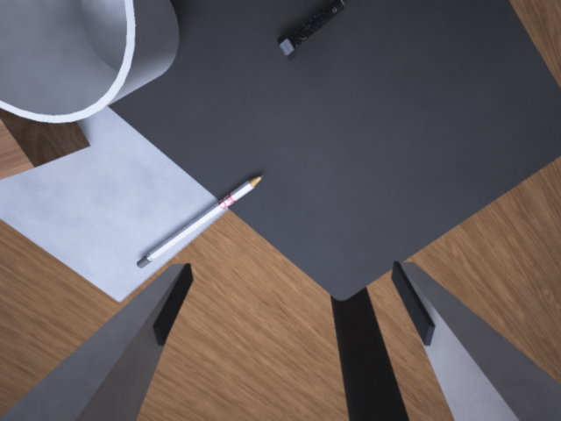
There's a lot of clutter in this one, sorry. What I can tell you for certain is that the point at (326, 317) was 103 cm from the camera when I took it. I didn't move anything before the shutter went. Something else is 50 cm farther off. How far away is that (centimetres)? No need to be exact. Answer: 153 cm
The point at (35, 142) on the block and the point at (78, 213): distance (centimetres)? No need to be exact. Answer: approximately 8 cm
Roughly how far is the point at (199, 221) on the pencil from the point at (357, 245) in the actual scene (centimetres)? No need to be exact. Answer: approximately 12 cm
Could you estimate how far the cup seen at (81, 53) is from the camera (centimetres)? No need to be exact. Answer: approximately 16 cm
